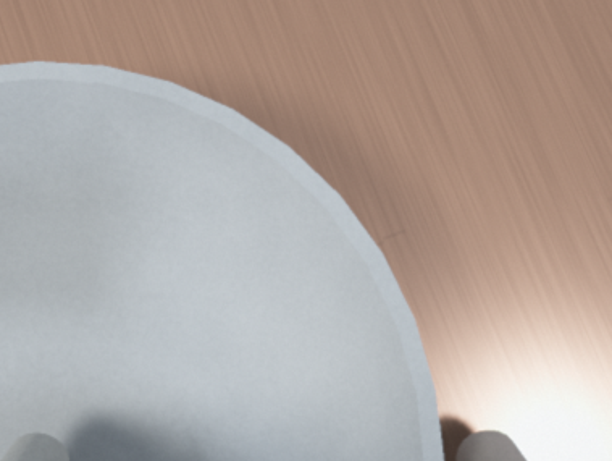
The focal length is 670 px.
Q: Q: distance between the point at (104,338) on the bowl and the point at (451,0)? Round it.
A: 0.1 metres
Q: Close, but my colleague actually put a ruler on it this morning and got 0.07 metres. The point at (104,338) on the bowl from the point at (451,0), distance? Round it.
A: 0.07 metres
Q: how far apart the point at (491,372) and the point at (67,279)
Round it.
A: 0.06 metres
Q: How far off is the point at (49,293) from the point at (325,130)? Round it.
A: 0.05 metres
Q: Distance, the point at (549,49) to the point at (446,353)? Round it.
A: 0.05 metres
